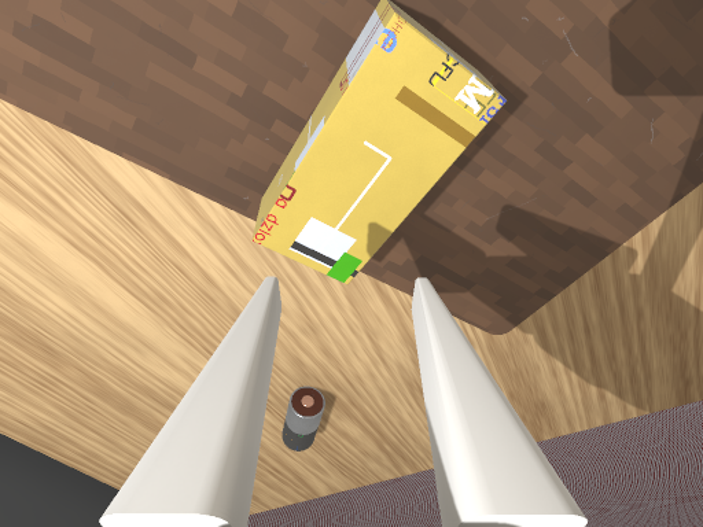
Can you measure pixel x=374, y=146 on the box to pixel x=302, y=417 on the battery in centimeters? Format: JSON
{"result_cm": 26.6}

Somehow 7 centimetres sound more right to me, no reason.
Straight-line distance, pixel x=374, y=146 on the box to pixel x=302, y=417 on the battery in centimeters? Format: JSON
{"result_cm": 26.6}

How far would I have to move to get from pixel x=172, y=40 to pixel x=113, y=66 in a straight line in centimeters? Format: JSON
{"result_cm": 3.5}

